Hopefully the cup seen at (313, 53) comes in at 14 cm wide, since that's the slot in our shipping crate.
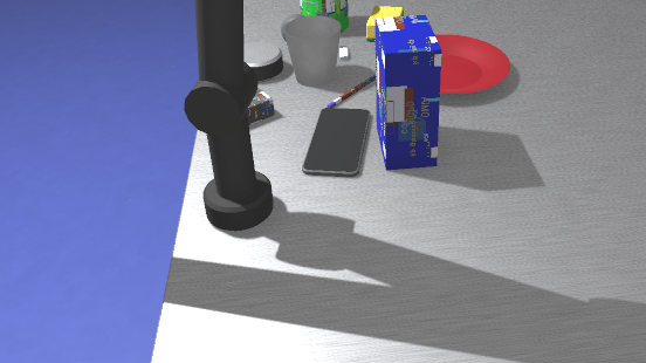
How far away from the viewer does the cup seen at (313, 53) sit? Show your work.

True size ≈ 7.3 cm
Opposite edges: (289, 50), (337, 50)
Size in the image = 337 − 289 = 48 px
Focal length ≈ 650 px
Distance = focal length × true size ÷ size in the image = 650 × 7.3 ÷ 48 = 98.9 cm
